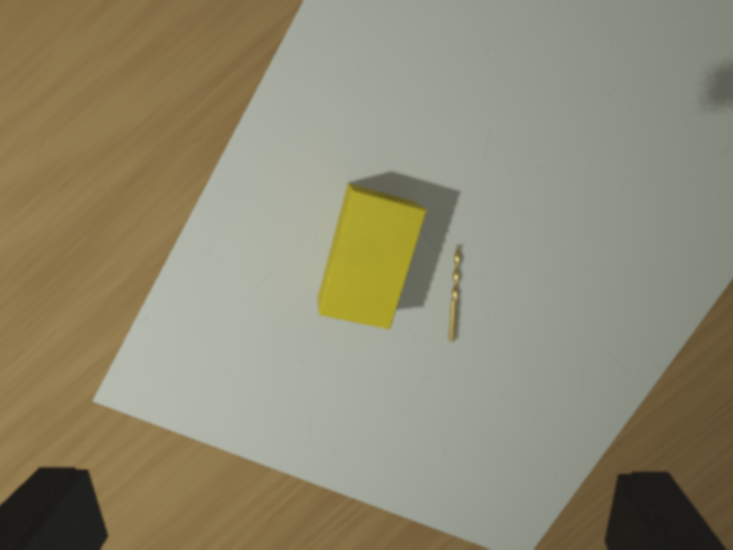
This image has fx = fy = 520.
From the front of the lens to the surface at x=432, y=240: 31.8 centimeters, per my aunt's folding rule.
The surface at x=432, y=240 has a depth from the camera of 31.8 centimeters.
